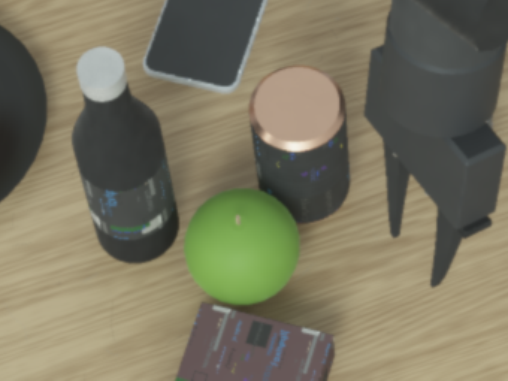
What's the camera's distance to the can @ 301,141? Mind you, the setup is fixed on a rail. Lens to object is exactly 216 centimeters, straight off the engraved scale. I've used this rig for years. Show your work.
Distance = 216.0 cm, as given
No estimate is needed, so the answer is 216.0 cm.
